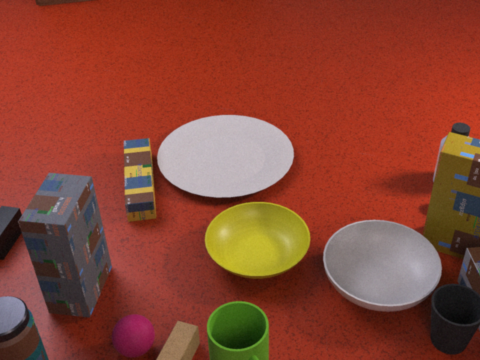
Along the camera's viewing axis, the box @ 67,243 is 83.1 centimetres out.
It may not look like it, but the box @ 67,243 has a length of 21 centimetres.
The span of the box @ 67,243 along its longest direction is 21 centimetres.
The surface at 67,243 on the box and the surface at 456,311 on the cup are 53.7 centimetres apart.
